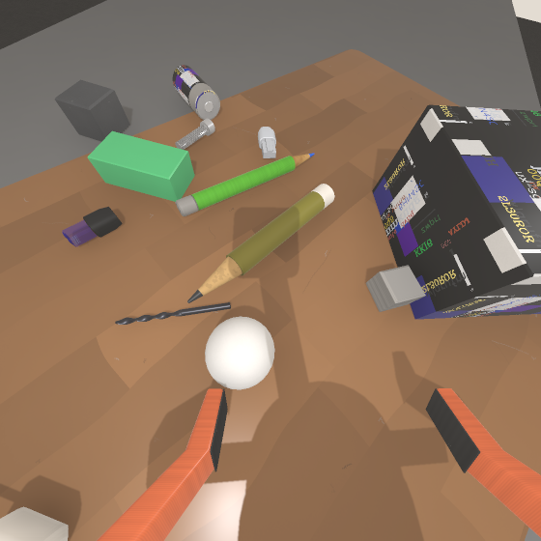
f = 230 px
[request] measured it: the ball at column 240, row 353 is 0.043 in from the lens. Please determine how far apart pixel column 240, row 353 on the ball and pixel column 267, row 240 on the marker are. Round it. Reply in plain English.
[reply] 3 in or so.
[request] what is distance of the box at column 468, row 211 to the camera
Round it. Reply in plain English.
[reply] Somewhere near 5 in.
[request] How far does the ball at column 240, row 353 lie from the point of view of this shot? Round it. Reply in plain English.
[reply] That 0.043 in doesn't fit this picture. I'd estimate 4 in.
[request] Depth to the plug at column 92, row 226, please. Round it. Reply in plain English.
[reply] It's 6 in away.
